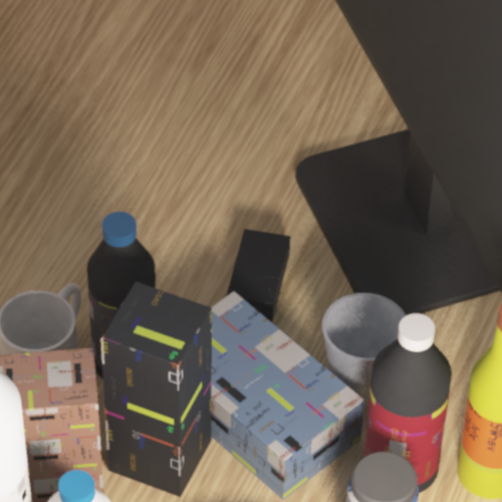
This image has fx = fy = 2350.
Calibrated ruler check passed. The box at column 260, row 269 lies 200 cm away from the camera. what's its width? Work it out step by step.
Distance from the camera ≈ 200.0 cm, as given
Endpoints: (234, 267), (282, 279)
Size in pixels = √((282 - 234)² + (279 - 267)²) = 49 px
Actual size = distance from the camera × size in pixels / focal length = 200.0 × 49 / 2350 = 4.2 cm
